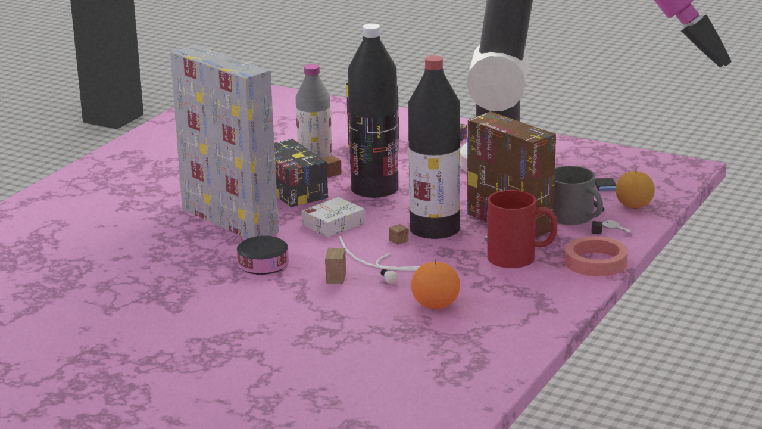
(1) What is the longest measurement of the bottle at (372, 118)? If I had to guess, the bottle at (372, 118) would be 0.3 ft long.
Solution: 1 ft.
